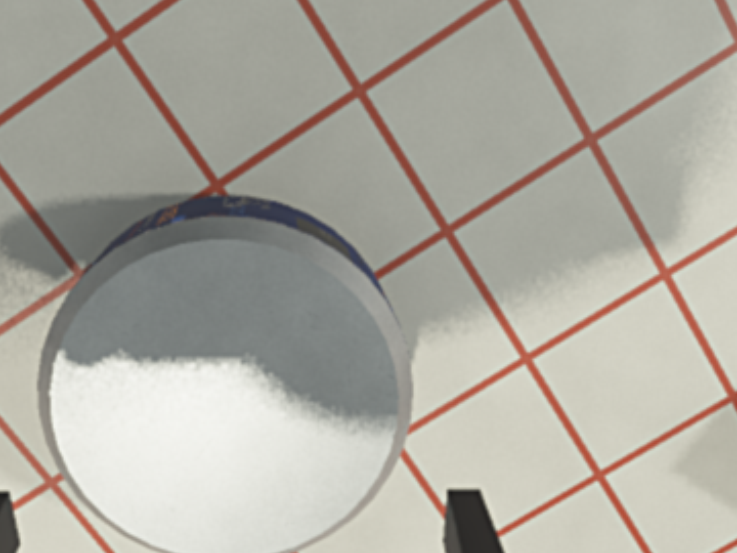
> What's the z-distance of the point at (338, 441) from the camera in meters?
0.185 m
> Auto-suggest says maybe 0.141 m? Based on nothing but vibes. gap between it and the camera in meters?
0.185 m
